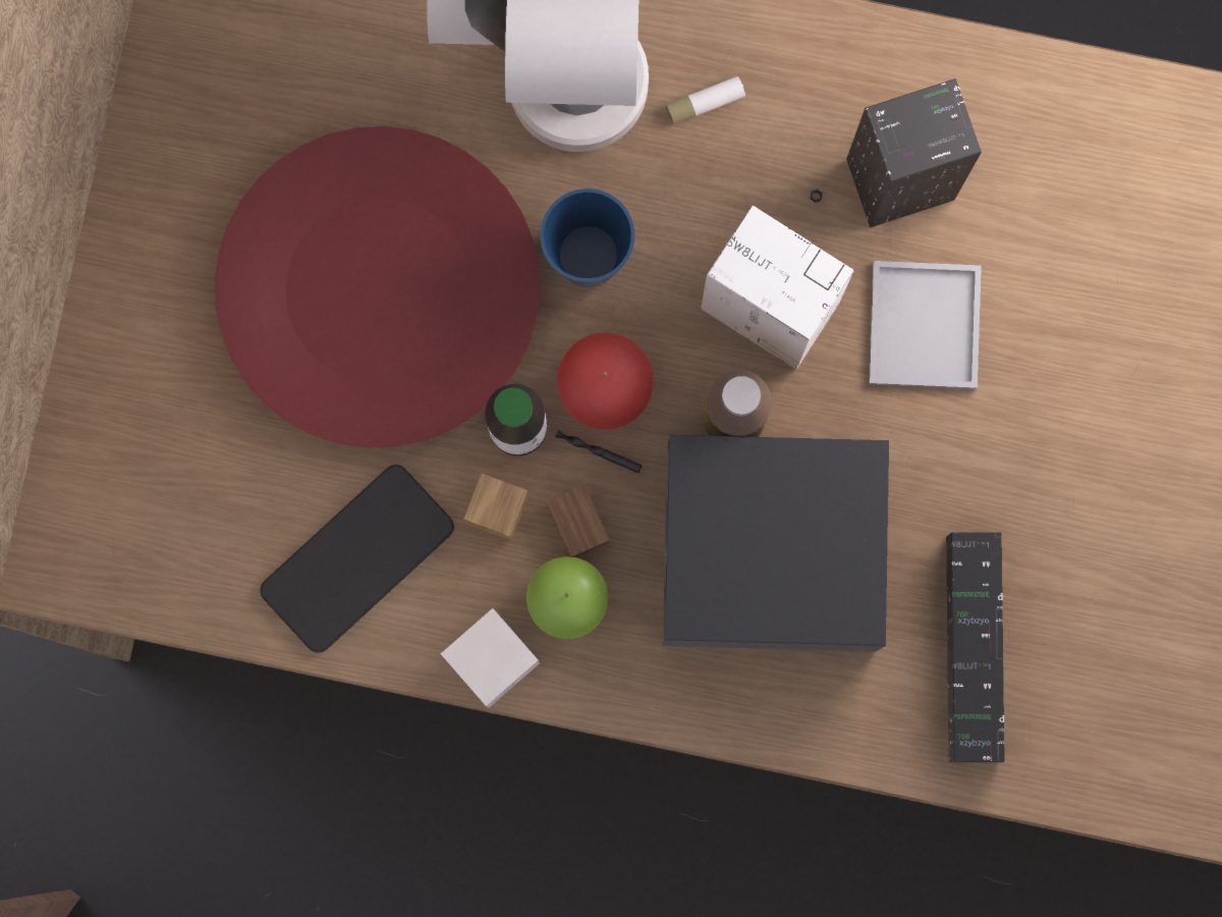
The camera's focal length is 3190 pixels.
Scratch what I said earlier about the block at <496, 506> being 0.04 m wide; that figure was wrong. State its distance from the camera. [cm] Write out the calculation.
True span ≈ 4.2 cm
Edges: (473, 497), (520, 515)
Span in pixels = √((520 - 473)² + (515 - 497)²) = 50 px
Depth = focal length · true span / span in pixels = 3190 · 4.2 / 50 = 268.0 cm
